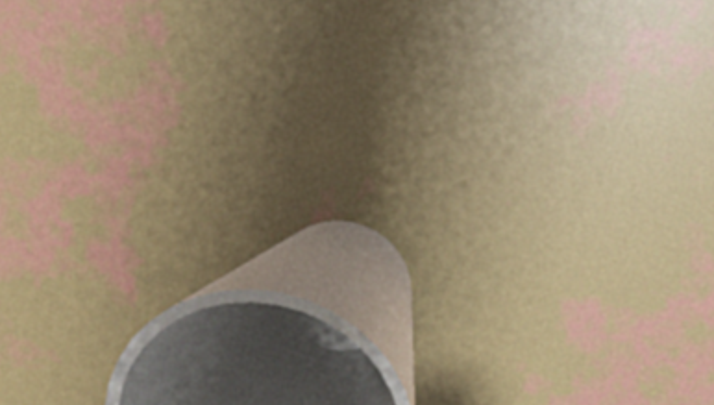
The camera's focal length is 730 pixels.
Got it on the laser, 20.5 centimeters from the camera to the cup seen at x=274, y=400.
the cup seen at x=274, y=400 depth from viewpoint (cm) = 20.5
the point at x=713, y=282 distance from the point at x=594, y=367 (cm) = 4.5
